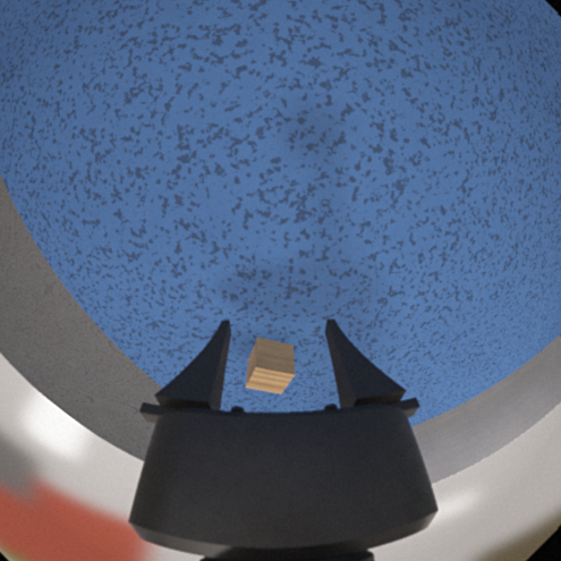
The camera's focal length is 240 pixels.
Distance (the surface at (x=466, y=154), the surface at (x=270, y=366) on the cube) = 0.223 metres
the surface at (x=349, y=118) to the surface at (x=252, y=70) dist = 0.063 metres
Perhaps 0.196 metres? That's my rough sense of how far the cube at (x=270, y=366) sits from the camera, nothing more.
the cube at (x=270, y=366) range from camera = 0.185 metres
